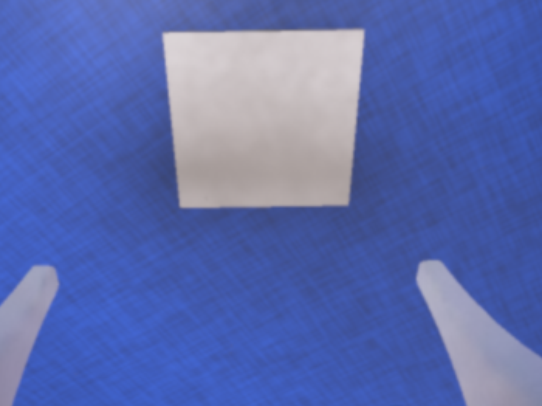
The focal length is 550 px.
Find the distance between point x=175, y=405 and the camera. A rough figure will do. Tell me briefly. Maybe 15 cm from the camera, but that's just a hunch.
Somewhere near 28 cm.
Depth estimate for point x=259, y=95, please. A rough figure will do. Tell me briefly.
Roughly 19 cm from the viewpoint.
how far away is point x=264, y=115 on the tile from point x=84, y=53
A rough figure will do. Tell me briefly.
~6 cm
